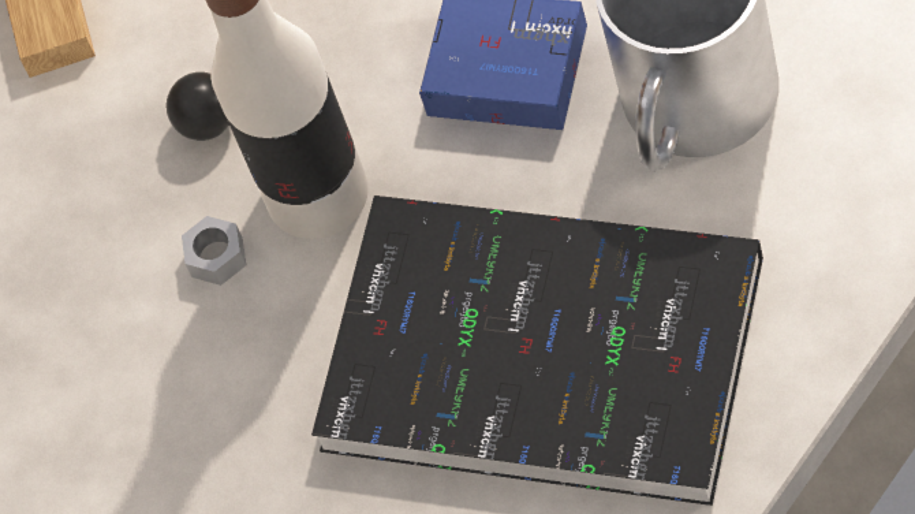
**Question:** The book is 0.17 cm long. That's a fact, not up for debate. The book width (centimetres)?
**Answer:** 15 cm

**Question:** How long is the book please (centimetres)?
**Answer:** I think there's been a mix-up: it looks like 22 cm, not 0.17 cm.

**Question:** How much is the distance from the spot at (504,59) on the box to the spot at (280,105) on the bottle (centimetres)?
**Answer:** 18 cm

